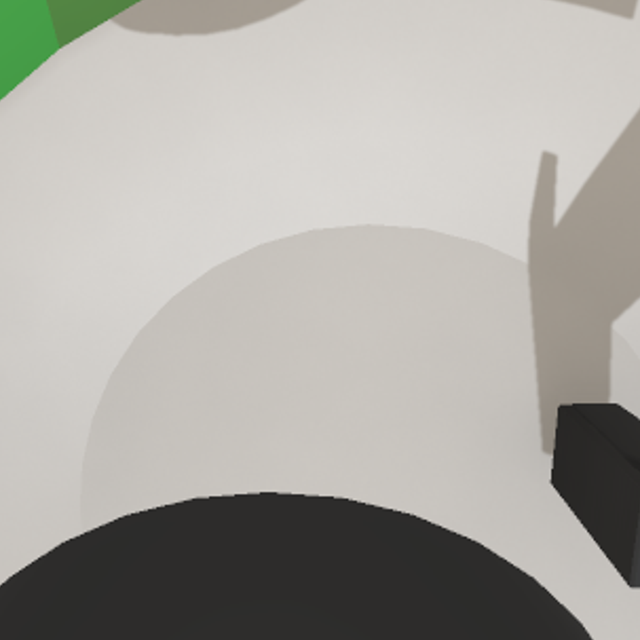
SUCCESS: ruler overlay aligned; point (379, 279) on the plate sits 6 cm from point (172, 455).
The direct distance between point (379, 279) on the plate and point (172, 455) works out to 6 cm.
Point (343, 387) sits 16 cm from the camera.
